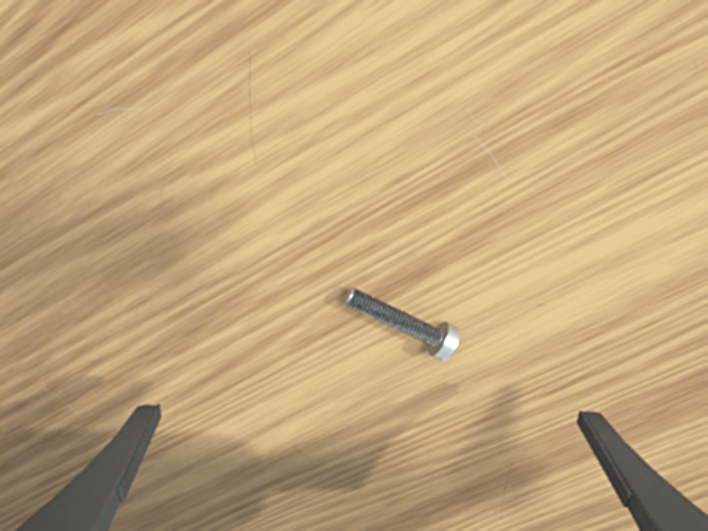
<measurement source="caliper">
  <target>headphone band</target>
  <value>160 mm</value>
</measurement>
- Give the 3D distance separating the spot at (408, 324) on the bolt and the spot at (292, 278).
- 37 mm.
